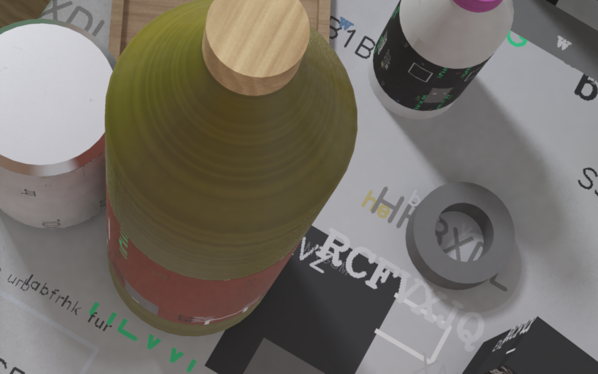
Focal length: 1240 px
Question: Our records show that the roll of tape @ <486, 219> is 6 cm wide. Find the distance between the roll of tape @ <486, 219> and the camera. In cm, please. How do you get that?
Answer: Physical span ≈ 6.0 cm, as given
Opposite edges: (421, 275), (498, 198)
Span in pixels = √((498 − 421)² + (275 − 198)²) = 109 px
Depth = focal length × physical span ÷ span in pixels = 1240 × 6.0 ÷ 109 = 68.3 cm
